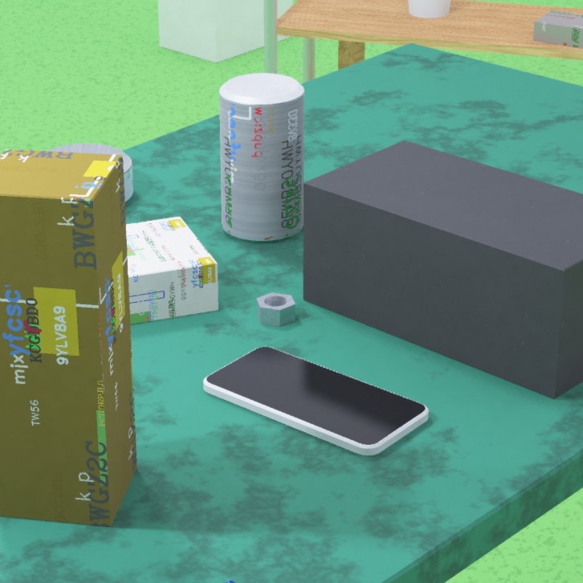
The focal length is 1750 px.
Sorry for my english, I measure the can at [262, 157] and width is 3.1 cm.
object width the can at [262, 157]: 3.1 cm
